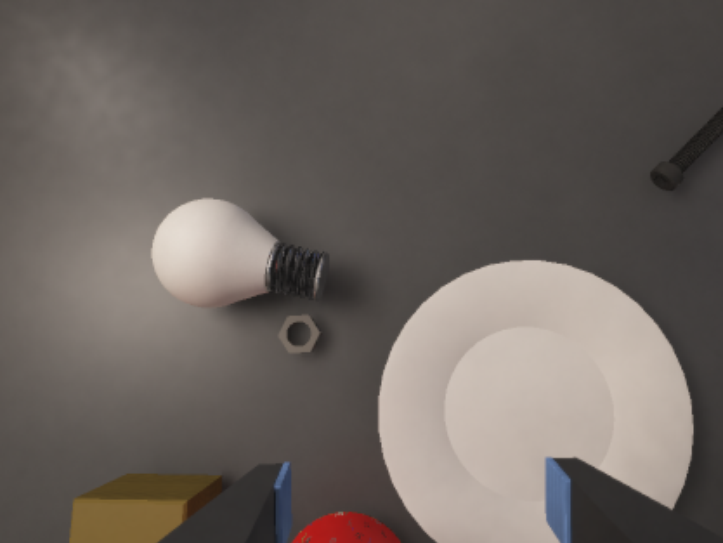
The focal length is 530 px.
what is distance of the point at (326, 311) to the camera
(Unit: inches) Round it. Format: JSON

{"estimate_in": 11}

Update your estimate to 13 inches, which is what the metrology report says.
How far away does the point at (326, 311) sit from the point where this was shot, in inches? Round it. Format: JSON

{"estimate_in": 13}

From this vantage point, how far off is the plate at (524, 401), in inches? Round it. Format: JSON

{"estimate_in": 12}

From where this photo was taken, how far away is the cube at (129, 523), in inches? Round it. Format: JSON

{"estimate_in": 10}

